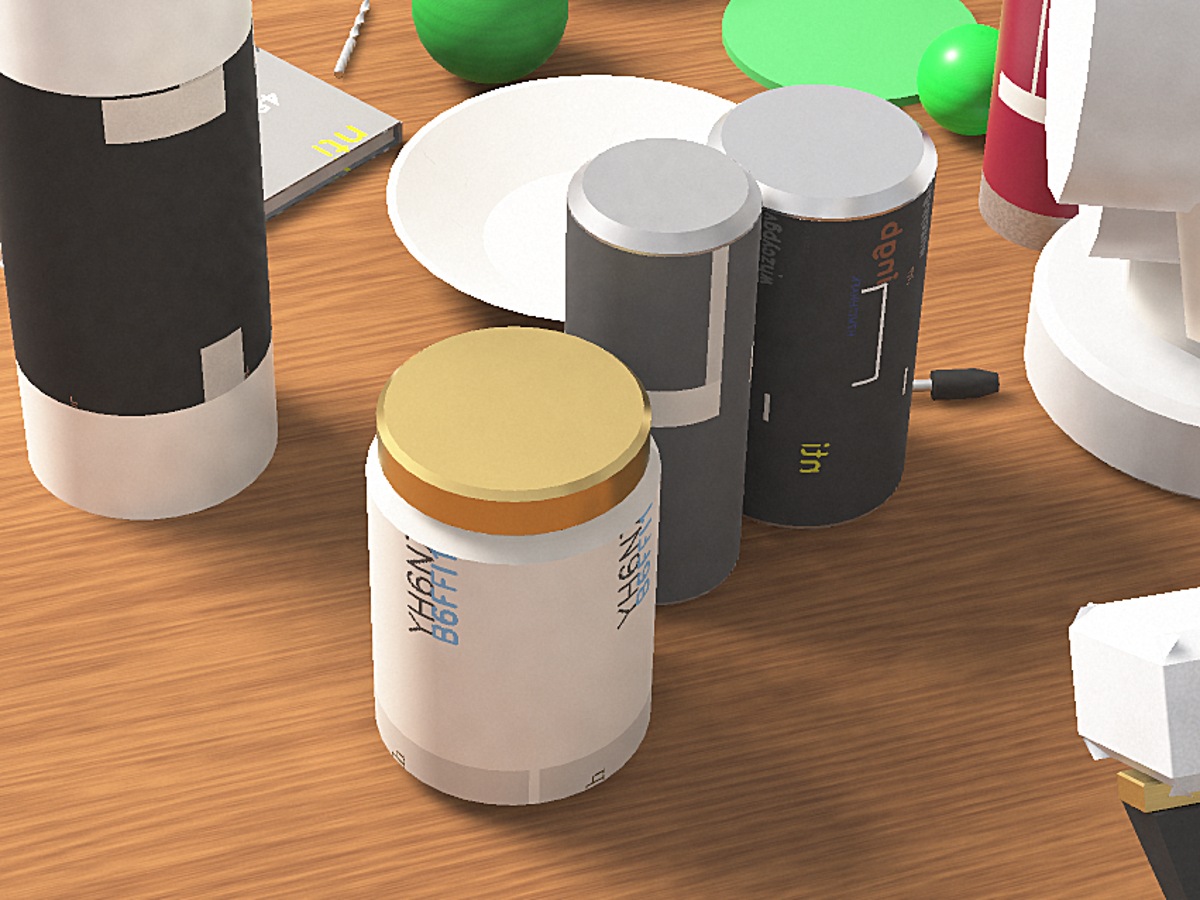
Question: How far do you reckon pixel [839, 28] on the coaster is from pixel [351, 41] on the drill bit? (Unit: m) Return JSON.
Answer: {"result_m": 0.183}

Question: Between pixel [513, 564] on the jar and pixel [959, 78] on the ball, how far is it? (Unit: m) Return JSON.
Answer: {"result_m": 0.364}

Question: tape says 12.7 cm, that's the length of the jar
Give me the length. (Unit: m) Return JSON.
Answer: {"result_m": 0.127}

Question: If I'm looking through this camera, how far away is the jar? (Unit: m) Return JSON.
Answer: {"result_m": 0.725}

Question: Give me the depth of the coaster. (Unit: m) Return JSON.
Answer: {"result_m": 1.099}

